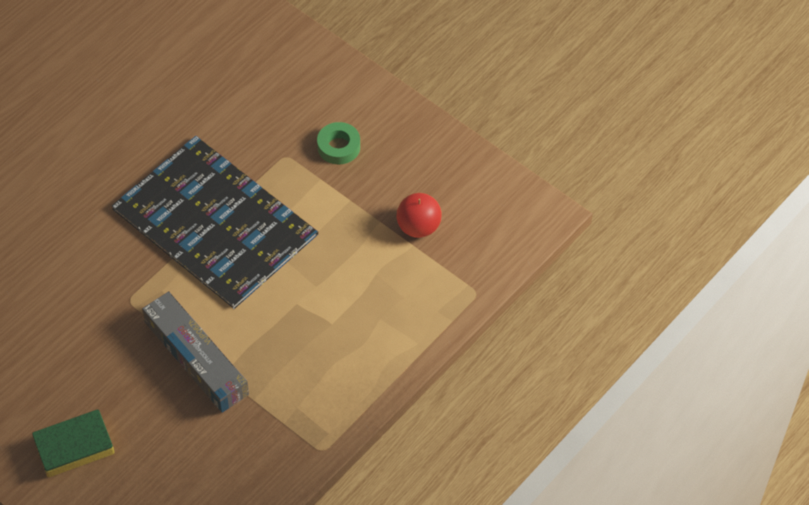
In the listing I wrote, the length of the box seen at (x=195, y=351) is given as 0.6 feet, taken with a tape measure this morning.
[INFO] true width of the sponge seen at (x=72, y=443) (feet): 0.2
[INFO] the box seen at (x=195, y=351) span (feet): 0.6
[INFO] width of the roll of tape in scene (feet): 0.2
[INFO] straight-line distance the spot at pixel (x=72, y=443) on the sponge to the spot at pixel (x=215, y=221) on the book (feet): 1.3
